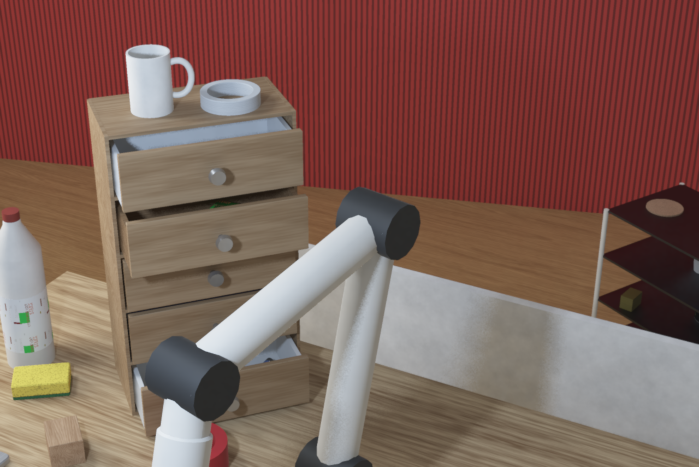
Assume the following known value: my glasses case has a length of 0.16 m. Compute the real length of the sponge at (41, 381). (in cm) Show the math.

Distance ≈ 214.7 cm
Endpoints: (11, 383), (71, 378)
Size in pixels = √((71 − 11)² + (383 − 378)²) = 60 px
Focal length ≈ 1200 px
Physical size = distance × size in pixels ÷ focal length = 214.7 × 60 ÷ 1200 = 10.7 cm
